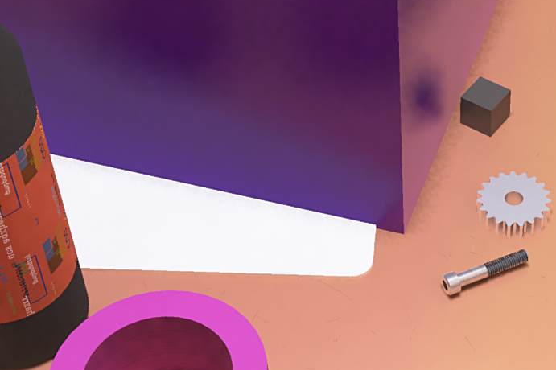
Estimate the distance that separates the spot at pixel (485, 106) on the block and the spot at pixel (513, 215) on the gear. 8.2cm.
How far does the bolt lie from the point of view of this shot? 82.1cm.
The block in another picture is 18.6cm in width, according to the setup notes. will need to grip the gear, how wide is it 4.4cm.
